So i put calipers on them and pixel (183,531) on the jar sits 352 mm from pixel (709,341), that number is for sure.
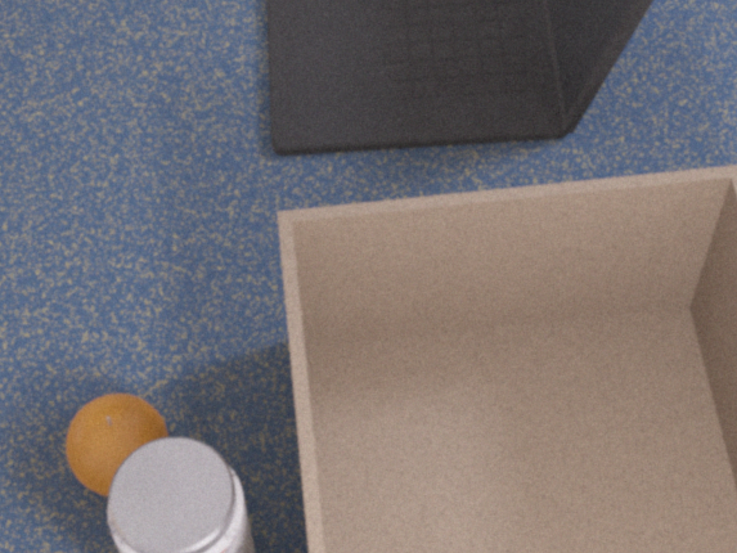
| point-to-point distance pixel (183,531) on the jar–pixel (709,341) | 352 mm |
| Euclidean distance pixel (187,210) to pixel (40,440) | 189 mm |
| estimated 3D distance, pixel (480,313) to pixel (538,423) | 77 mm |
